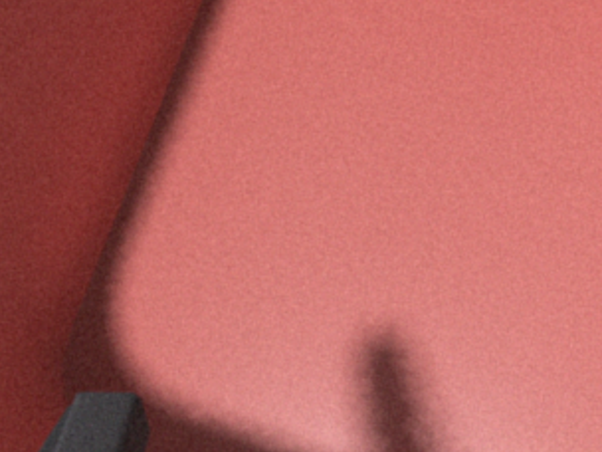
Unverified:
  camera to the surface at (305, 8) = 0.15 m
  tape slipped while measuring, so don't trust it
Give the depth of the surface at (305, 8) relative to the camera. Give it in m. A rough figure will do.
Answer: ~0.19 m
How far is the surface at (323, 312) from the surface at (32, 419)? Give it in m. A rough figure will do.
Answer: ~0.06 m
